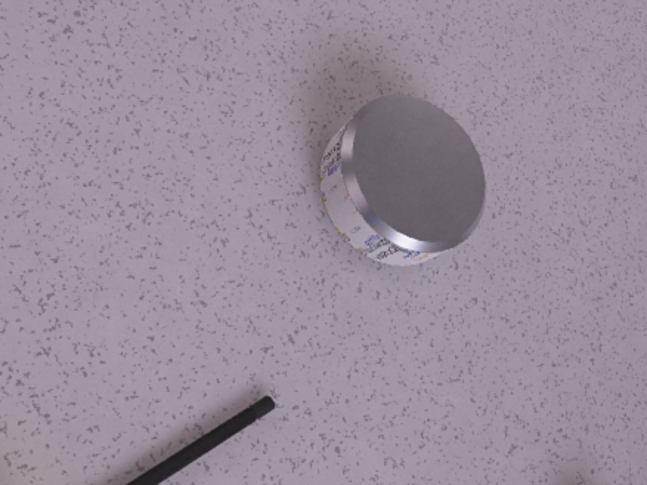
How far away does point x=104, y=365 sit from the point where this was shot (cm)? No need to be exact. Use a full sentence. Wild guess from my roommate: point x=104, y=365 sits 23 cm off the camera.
The distance from the camera to point x=104, y=365 is 26 cm.
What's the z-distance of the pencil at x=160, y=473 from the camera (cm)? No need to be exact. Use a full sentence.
Seen from the camera, the pencil at x=160, y=473 lies at a depth of 25 cm.
